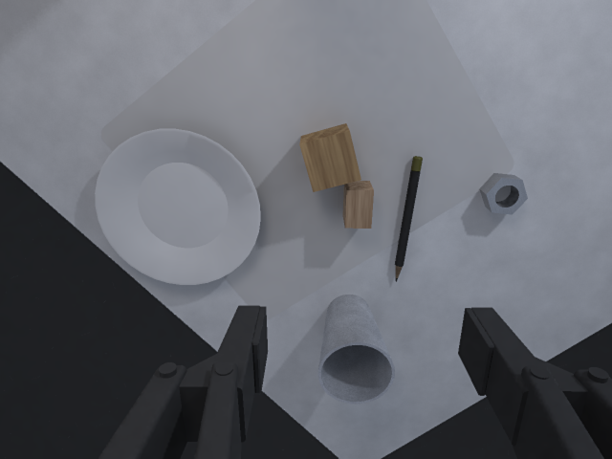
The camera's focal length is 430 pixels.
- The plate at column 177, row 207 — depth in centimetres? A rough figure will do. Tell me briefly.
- 48 cm.
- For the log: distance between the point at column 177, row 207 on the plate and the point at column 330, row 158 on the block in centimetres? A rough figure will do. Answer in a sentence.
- My estimate is 19 cm.
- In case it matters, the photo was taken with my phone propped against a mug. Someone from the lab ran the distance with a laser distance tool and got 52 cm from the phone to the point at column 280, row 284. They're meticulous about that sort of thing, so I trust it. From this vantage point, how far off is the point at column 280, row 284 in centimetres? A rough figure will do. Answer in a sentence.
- You said it's 52 cm.
